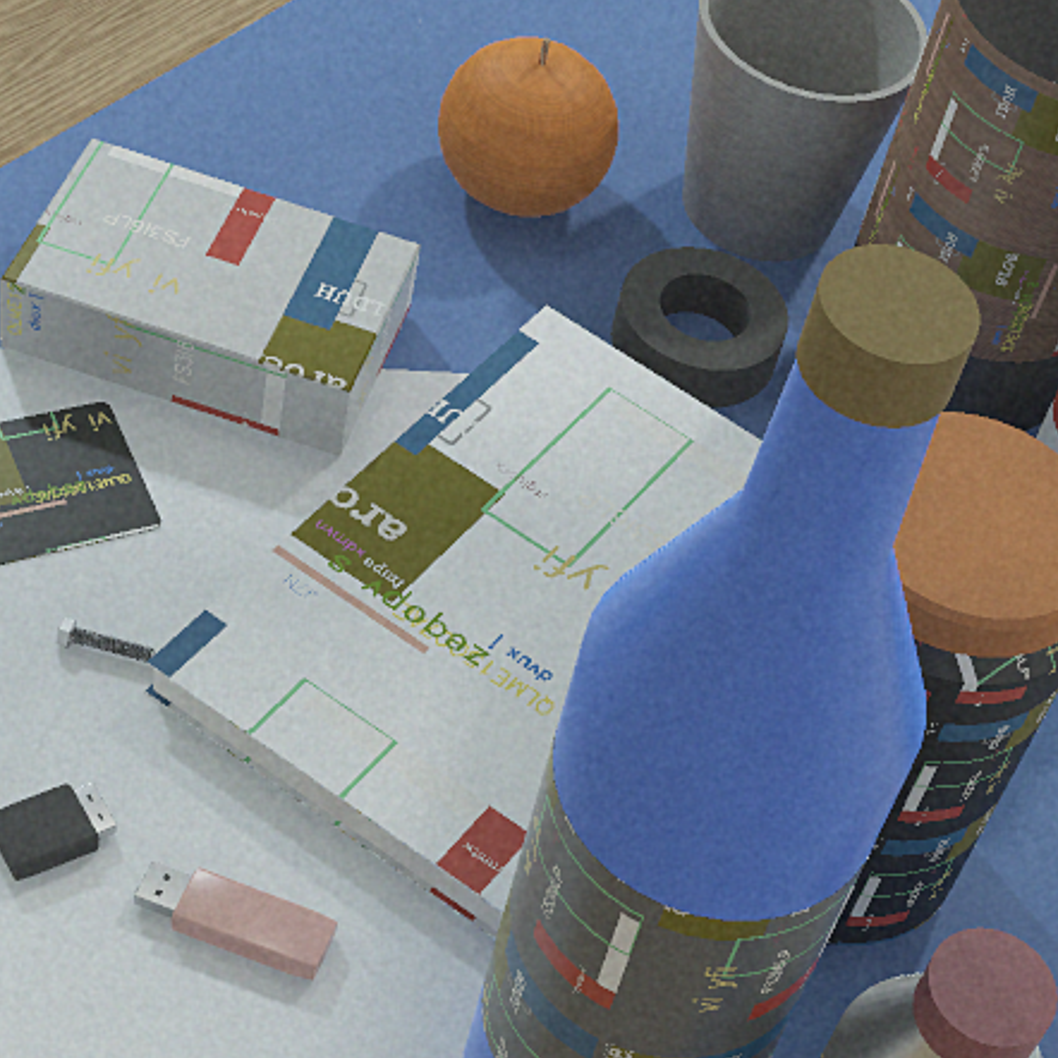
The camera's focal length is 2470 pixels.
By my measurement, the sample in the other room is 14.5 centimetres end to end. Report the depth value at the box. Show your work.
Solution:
True span ≈ 11.9 cm
Endpoints: (29, 236), (387, 353)
Span in pixels = sqrt((387 - 29)^2 + (353 - 236)^2) = 377 px
Depth = focal length * true span / span in pixels = 2470 * 11.9 / 377 = 78.0 cm
